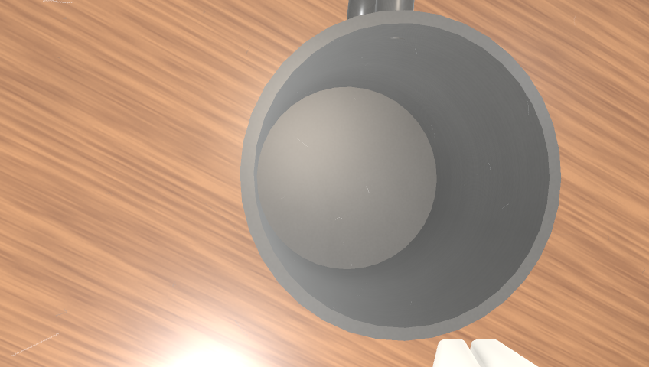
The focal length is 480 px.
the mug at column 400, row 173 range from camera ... 19 centimetres
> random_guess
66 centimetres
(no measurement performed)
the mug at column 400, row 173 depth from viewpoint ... 19 centimetres
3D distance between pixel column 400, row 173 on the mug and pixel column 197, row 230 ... 8 centimetres
